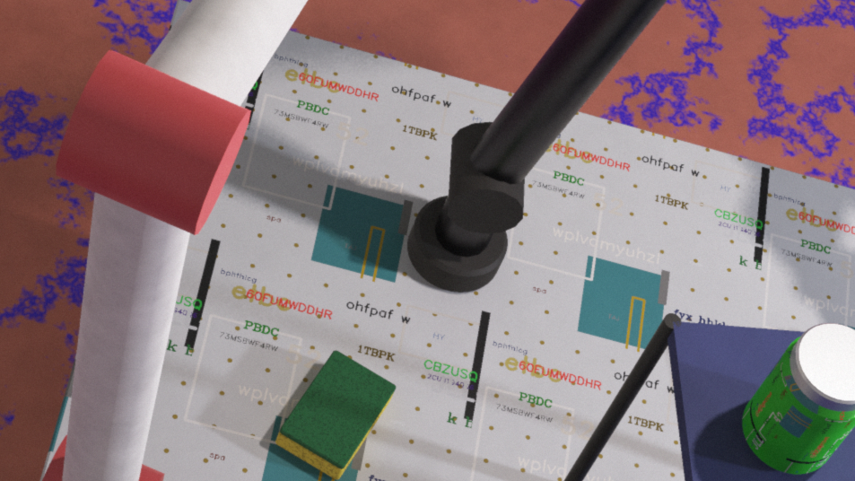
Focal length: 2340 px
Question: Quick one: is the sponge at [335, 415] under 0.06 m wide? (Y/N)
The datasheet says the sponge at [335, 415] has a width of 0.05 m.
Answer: Y

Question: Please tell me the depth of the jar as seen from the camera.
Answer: approx. 1.3 m

